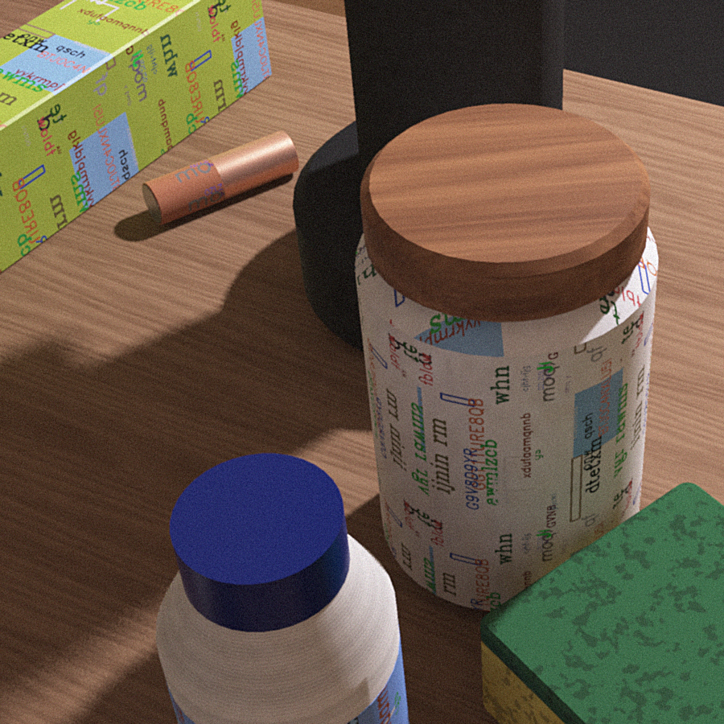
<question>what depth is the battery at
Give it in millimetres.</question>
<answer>460 mm</answer>
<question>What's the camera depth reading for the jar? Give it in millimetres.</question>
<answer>282 mm</answer>
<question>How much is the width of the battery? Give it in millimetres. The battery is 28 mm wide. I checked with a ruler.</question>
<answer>28 mm</answer>
